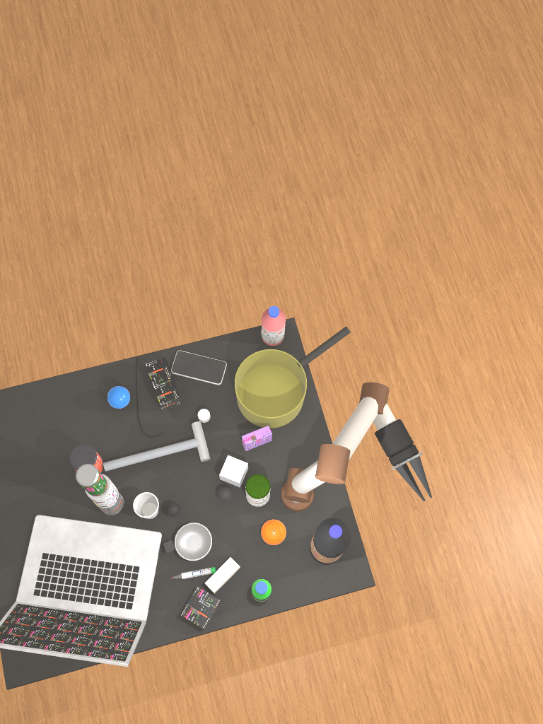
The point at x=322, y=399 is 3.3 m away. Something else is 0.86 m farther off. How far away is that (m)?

4.16 m.

